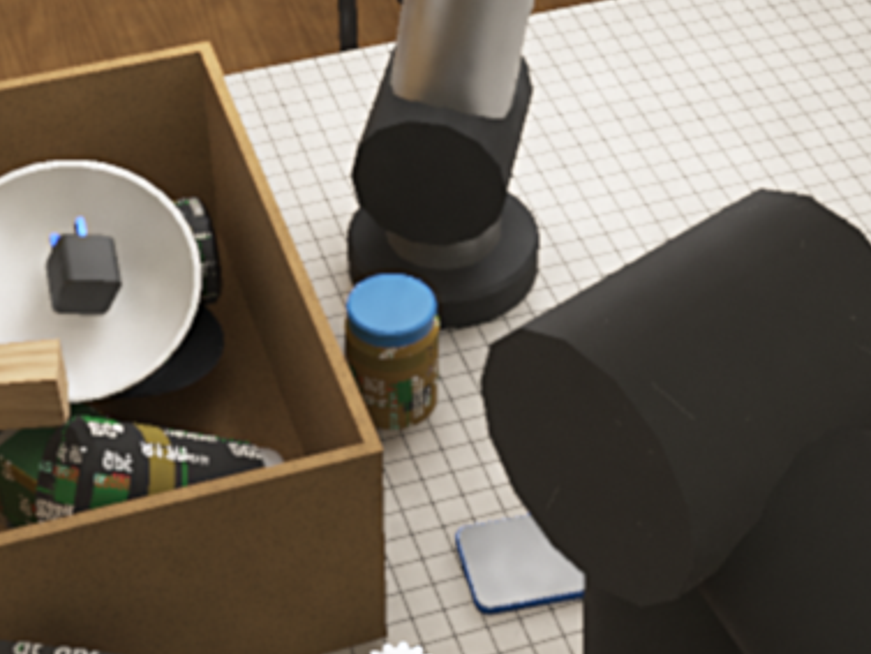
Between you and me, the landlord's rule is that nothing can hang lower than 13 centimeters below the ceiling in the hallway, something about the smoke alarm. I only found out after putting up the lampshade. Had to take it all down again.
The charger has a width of 4.4 centimeters.
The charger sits 115 centimeters from the camera.
